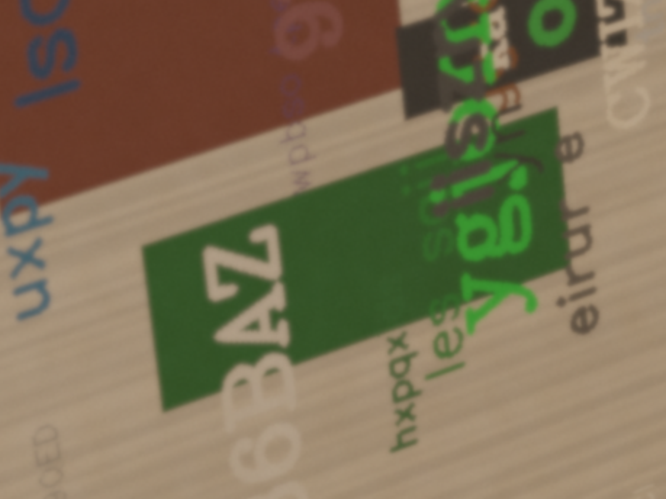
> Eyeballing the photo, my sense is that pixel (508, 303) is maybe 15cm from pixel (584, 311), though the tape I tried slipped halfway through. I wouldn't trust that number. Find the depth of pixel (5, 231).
42.5cm
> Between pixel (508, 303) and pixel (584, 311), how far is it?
1cm
